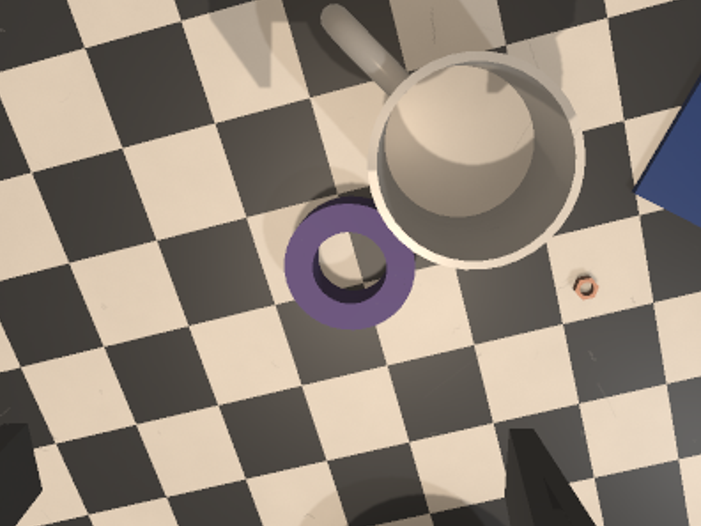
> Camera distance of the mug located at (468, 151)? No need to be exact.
Approx. 28 cm
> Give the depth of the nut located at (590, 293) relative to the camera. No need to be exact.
Approx. 29 cm
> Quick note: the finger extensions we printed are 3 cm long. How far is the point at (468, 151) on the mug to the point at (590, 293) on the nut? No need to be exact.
Approx. 9 cm
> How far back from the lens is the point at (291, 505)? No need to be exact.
Approx. 34 cm
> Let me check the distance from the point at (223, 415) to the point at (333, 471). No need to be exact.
Approx. 6 cm
